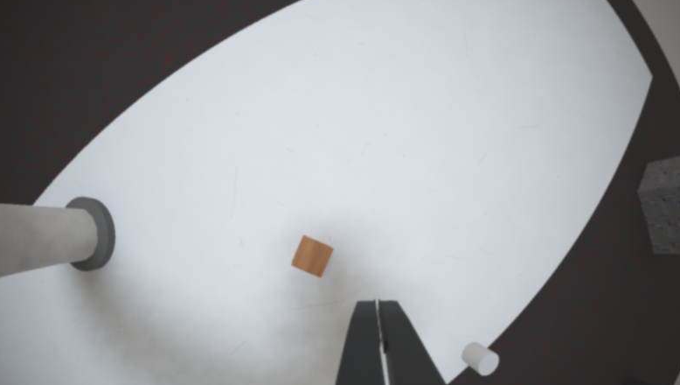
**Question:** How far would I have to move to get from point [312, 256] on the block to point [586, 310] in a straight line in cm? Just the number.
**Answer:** 171.8

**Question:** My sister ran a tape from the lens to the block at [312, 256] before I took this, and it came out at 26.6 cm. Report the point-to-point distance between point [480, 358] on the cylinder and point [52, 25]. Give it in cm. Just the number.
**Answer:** 203.6

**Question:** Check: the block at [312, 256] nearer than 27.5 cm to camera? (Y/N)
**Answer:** Y

